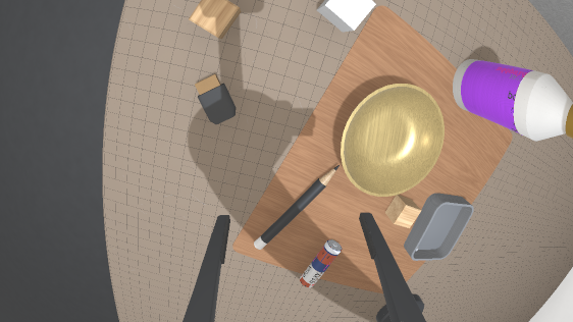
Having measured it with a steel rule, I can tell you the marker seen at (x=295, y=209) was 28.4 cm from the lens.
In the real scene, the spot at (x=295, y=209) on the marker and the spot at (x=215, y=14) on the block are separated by 20.2 cm, point to point.
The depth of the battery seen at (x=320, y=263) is 31.1 cm.
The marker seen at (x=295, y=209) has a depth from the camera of 28.4 cm.
